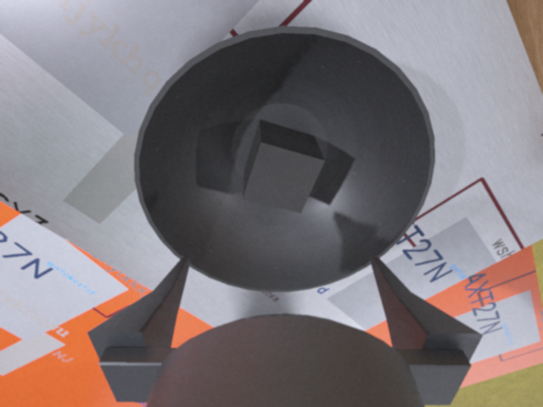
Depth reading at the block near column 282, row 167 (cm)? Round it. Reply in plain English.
It's roughly 22 cm from the lens.

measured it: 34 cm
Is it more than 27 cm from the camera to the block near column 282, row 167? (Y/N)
Y.

